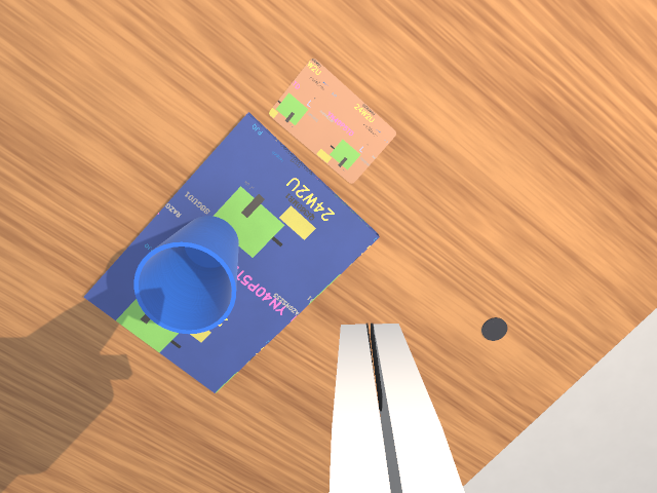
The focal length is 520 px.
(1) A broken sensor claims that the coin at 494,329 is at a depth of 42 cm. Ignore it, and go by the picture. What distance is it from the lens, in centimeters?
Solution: 46.4 cm
